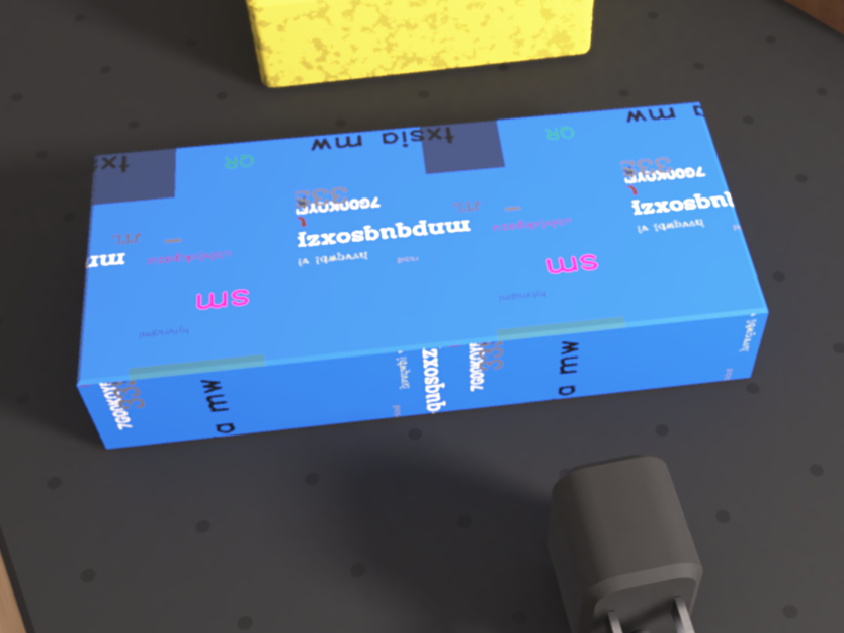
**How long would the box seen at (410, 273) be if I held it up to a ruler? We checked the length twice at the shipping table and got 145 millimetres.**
145 millimetres

